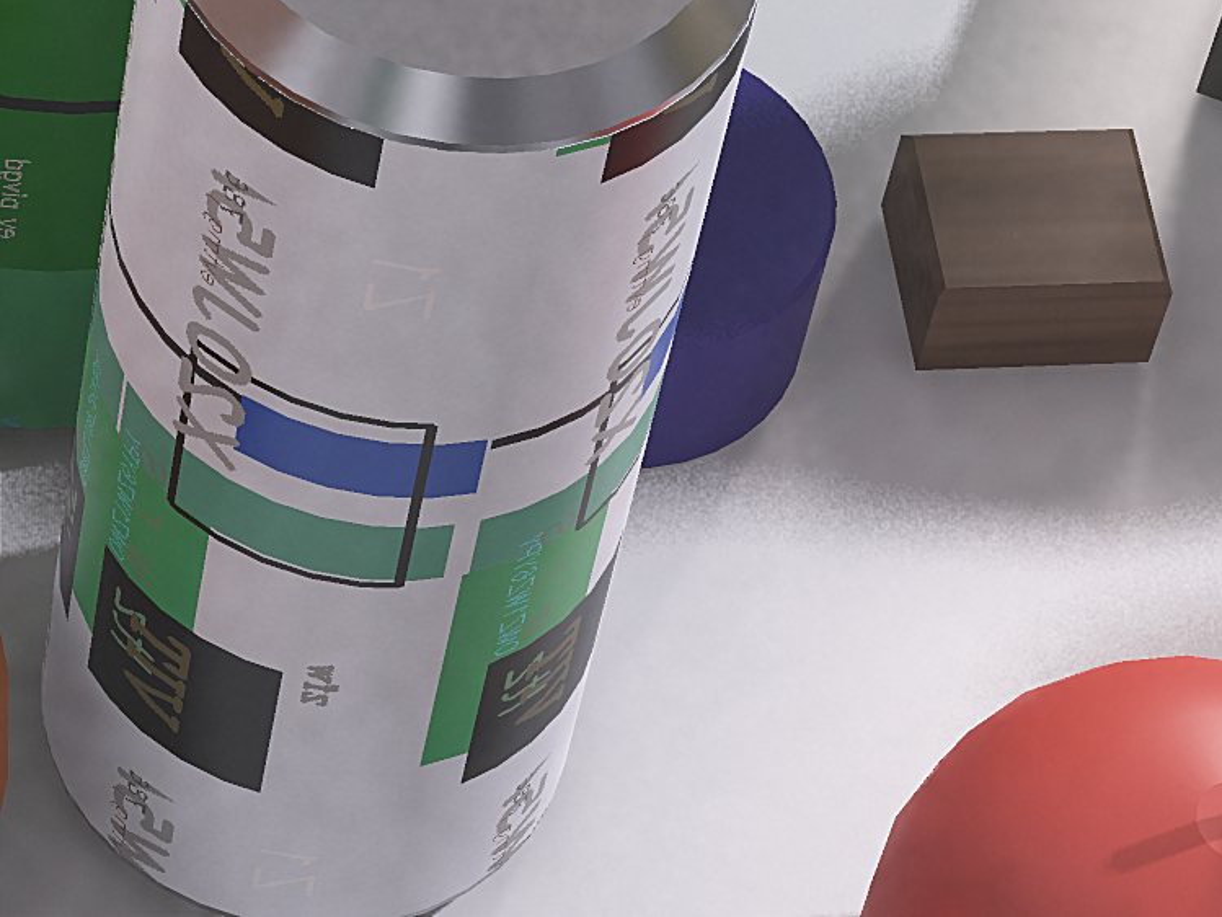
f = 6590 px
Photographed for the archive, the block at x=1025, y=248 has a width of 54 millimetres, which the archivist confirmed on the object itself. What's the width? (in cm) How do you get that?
Physical size = 5.4 cm (your figure)
So the width is 5.4 cm.
